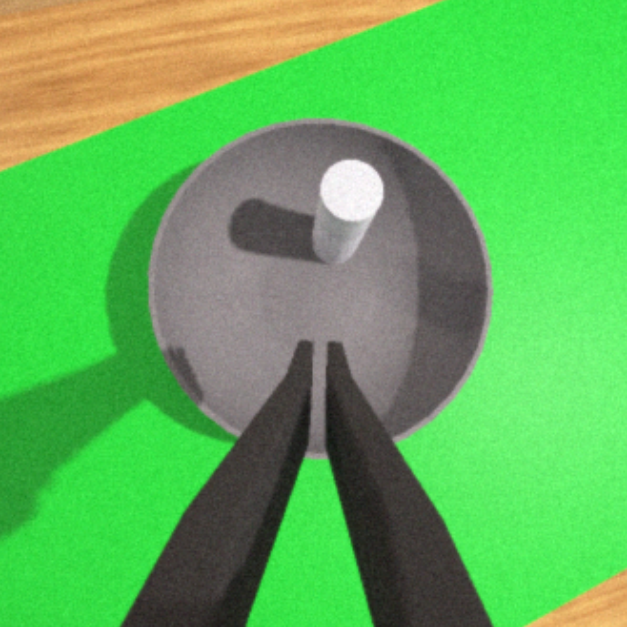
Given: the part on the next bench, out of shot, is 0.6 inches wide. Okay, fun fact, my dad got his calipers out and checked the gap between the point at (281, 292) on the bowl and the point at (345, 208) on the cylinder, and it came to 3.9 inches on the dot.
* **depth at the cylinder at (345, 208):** 8.8 inches
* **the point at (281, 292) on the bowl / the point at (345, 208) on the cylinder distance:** 3.9 inches
